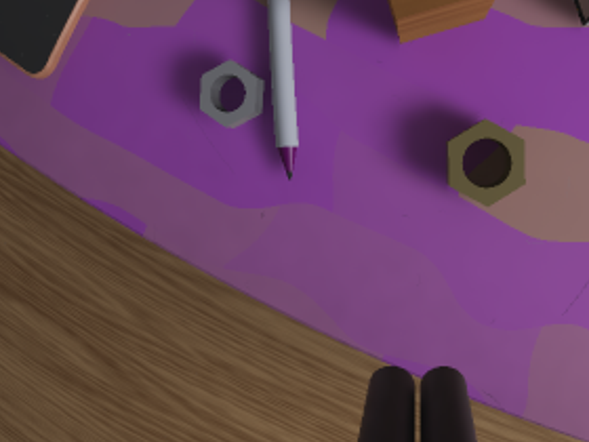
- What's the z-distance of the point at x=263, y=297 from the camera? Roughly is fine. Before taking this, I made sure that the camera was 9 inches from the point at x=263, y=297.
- 9 inches
